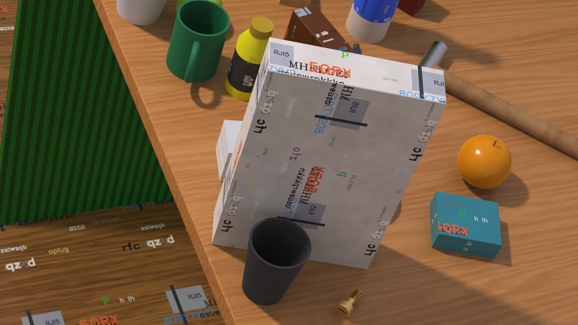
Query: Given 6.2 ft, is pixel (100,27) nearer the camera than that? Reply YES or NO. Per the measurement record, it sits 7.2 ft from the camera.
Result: NO.
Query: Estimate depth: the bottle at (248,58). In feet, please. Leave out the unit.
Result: 5.3
